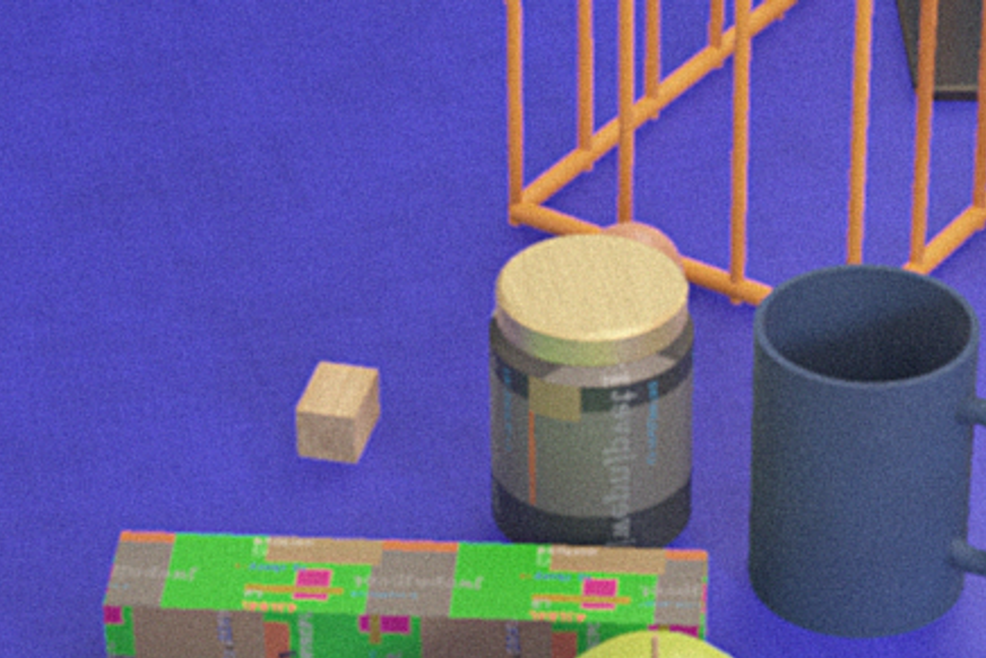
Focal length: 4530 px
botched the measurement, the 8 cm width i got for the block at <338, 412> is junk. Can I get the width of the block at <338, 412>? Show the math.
Depth ≈ 171.5 cm
Endpoints: (297, 407), (375, 417)
Apparent size = √((375 − 297)² + (417 − 407)²) = 79 px
Actual size = depth × apparent size ÷ focal length = 171.5 × 79 ÷ 4530 = 3.0 cm
